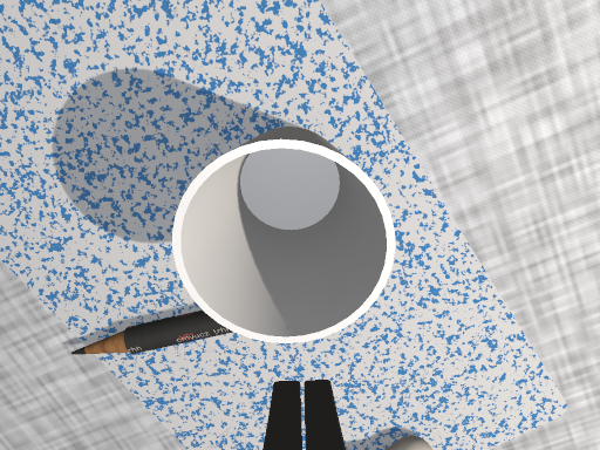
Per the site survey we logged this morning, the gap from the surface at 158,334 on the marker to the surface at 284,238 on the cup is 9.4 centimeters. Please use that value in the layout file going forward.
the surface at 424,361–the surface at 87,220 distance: 21.7 centimeters.
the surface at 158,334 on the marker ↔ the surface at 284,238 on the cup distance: 9.4 centimeters.
